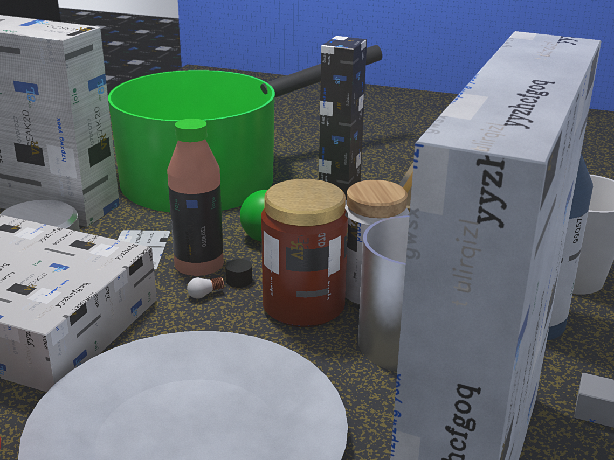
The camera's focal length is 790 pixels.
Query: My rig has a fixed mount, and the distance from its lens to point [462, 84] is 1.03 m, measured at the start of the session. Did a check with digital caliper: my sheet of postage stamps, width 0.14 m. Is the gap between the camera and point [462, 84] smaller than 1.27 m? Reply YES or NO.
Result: YES
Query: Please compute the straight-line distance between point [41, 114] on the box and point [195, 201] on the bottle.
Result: About 0.17 m
